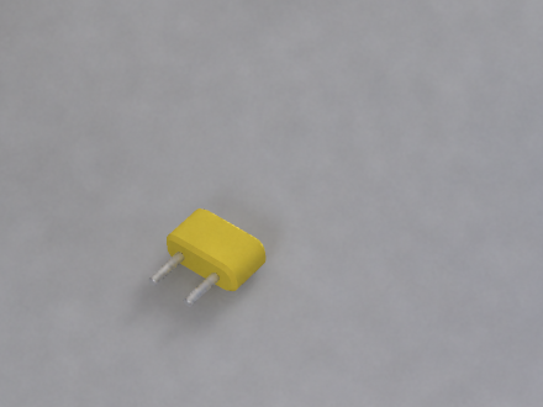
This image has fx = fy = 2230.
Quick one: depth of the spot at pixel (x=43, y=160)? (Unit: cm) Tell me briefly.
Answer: That's 98.7 cm.
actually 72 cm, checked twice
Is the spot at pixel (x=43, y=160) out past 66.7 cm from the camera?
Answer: yes
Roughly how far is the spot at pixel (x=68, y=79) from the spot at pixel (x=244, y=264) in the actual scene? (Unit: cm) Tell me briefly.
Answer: Straight line: 11.1 cm.
